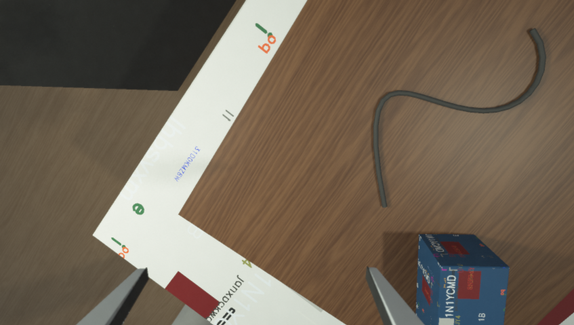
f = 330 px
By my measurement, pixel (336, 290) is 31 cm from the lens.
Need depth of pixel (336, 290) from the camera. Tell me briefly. It's 31 cm away.
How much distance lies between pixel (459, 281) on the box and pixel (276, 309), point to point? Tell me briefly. 17.1 cm
